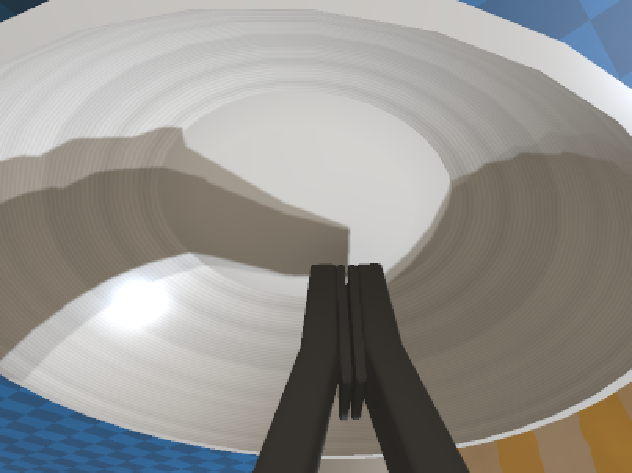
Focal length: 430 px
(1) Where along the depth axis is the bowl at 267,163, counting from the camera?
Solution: I'd estimate 9.2 cm.
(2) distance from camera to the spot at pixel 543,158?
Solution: Roughly 6.9 cm from the viewpoint.
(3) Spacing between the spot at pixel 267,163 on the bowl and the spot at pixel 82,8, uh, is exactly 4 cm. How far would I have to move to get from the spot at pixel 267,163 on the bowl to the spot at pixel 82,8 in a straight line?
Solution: The answer is 4 cm.
